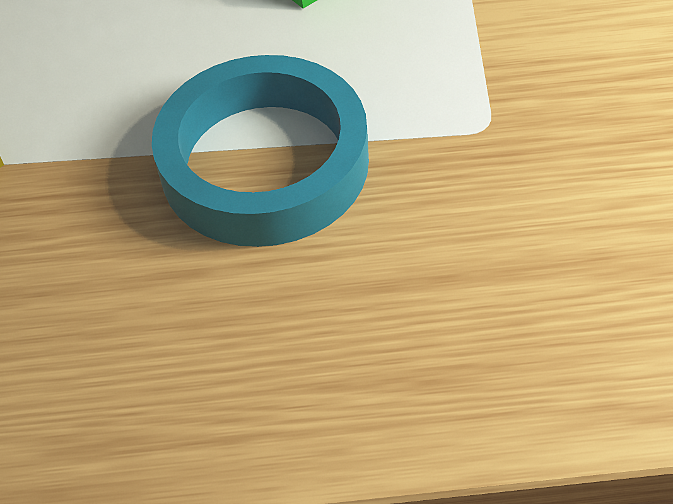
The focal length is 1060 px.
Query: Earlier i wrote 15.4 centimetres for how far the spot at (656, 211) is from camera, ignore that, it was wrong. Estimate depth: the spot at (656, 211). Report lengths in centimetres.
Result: 48 centimeters
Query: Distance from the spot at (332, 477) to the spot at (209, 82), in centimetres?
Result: 20.6 centimeters
